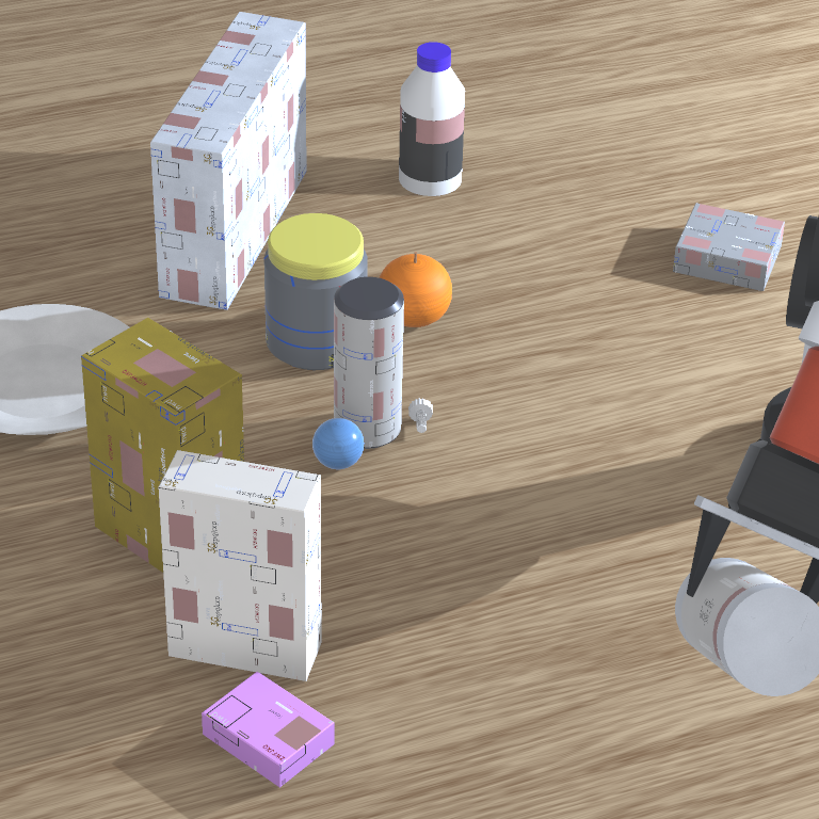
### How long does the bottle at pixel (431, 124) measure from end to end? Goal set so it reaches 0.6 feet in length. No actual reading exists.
0.5 feet

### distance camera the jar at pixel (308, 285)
6.3 feet

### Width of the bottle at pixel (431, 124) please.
0.2 feet

